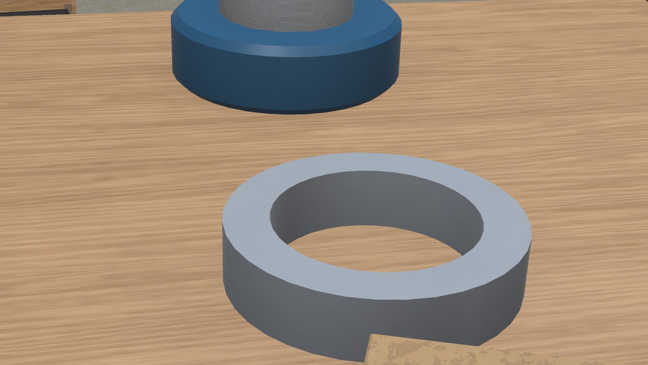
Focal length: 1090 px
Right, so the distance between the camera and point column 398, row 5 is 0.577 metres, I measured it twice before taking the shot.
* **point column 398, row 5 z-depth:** 0.577 metres
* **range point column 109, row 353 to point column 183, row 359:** 0.02 metres
